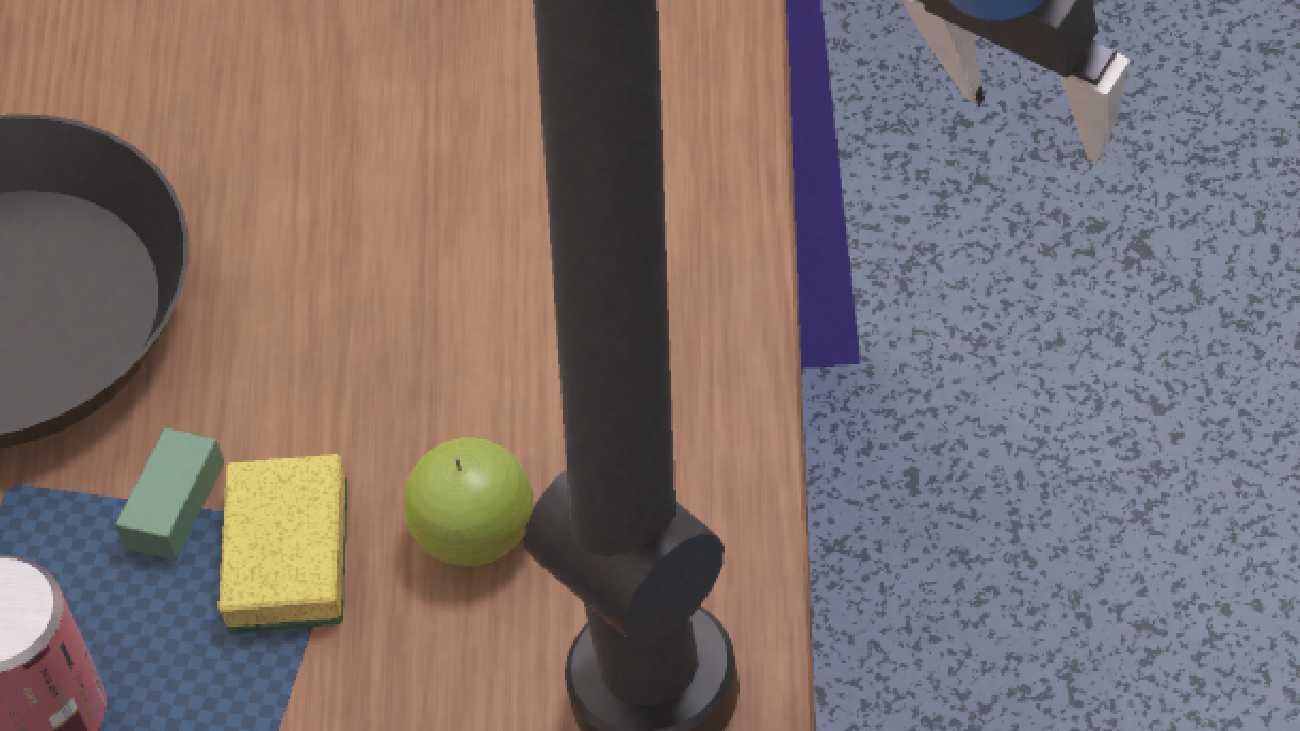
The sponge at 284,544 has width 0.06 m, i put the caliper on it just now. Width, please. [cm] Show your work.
True span = 6.0 cm (given)
So the width is 6.0 cm.
